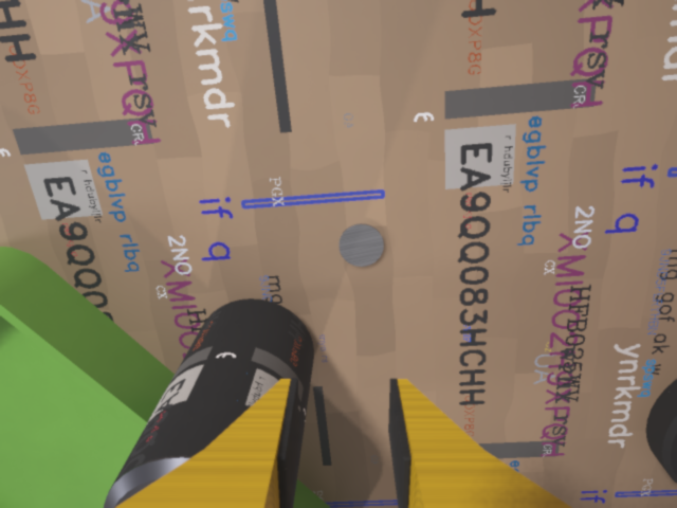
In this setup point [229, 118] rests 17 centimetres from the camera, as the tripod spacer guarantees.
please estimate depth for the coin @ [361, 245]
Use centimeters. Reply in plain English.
Depth: 18.4 centimeters.
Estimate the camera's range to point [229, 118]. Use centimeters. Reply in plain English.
You said it's 17 centimeters.
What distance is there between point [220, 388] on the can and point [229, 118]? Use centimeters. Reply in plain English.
It comes to 9 centimeters.
